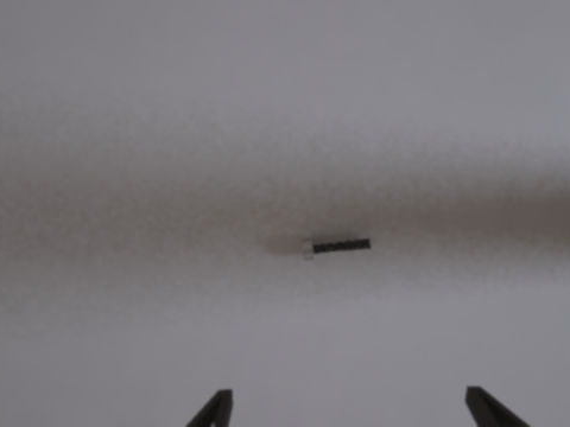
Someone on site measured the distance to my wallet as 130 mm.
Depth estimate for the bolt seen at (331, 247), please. roughly 192 mm
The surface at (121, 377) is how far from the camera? roughly 230 mm
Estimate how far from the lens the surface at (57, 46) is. roughly 177 mm
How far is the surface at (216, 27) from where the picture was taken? roughly 171 mm
